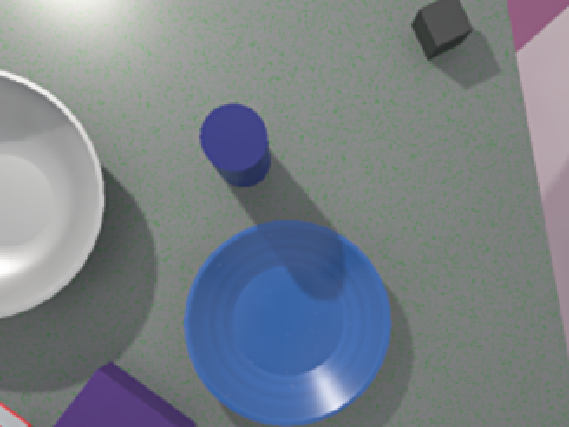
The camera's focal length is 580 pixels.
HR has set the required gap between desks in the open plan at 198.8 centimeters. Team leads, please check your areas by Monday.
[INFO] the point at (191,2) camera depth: 44.3 centimeters.
